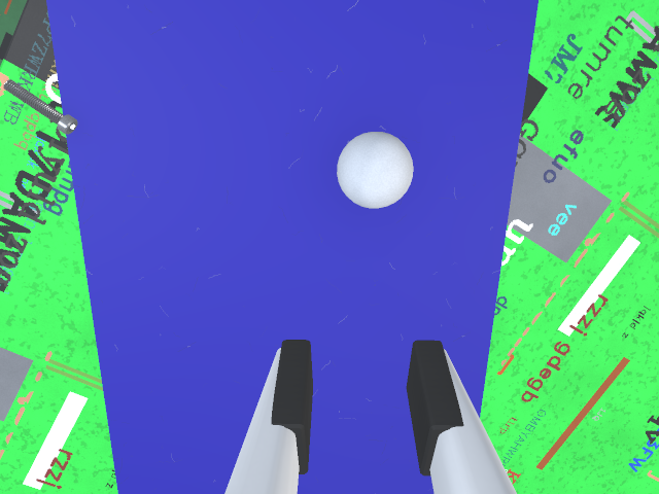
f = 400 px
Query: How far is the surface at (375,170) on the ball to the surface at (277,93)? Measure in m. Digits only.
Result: 0.071
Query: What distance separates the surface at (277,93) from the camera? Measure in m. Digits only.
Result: 0.214
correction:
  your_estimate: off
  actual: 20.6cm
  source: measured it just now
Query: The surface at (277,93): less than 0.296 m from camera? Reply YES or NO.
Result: YES
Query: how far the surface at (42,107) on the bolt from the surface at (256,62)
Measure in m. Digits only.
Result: 0.104
